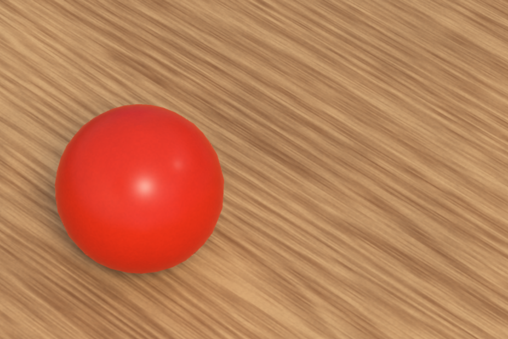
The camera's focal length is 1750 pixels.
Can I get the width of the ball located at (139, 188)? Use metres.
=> Around 0.042 m across.
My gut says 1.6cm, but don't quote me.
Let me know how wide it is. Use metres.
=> Around 0.042 m across.
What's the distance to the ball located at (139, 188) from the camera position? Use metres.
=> Approximately 0.421 m.
